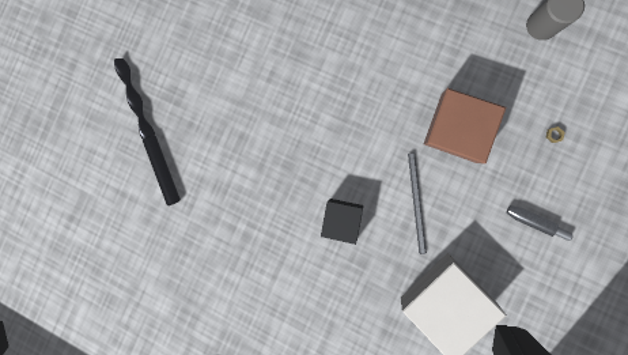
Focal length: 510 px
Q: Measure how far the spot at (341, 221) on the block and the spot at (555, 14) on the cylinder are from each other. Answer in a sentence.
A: My estimate is 182 mm.
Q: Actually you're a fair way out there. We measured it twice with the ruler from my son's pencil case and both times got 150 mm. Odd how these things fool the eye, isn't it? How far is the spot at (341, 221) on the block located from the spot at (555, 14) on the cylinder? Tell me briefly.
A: Straight line: 150 mm.
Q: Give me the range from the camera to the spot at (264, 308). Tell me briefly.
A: Depth: 311 mm.
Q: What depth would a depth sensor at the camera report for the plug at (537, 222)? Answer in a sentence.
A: The camera is 280 mm from the plug at (537, 222).
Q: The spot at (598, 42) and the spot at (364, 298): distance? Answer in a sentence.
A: I get 193 mm.
